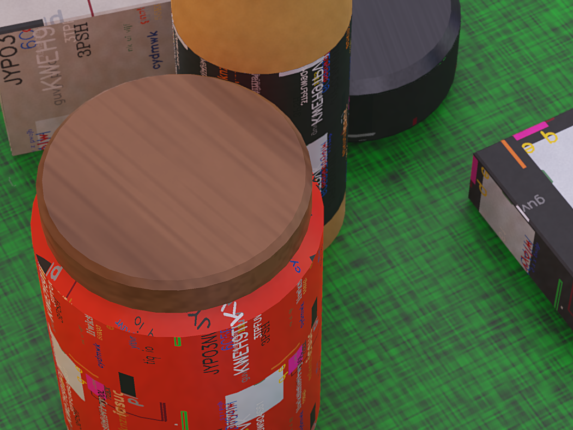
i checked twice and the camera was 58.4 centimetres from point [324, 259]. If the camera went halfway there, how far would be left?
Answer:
29.2 centimetres
